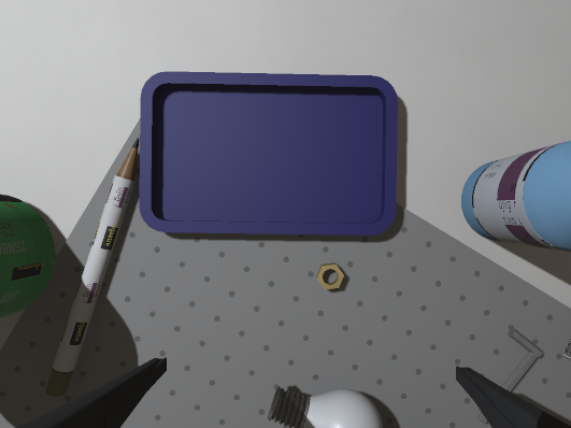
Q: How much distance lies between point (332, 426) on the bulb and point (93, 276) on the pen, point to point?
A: about 143 millimeters
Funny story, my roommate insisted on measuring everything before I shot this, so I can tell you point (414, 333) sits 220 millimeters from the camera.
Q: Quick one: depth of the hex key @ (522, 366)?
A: about 214 millimeters
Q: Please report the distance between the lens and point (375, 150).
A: about 218 millimeters
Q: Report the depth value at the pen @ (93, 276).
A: about 217 millimeters
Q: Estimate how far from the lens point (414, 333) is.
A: 220 millimeters
